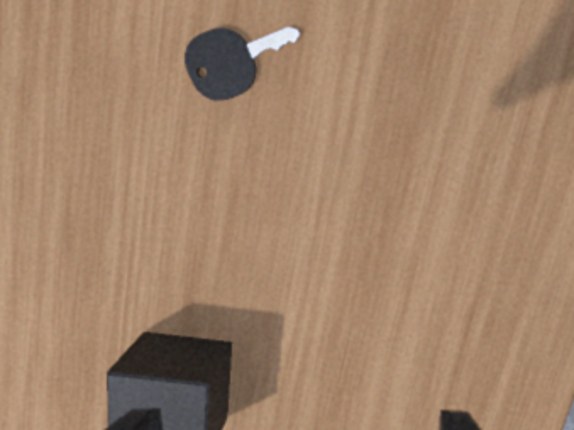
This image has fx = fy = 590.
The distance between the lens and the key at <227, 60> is 25 cm.
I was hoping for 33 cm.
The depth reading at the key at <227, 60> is 25 cm.
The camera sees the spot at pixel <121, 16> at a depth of 25 cm.
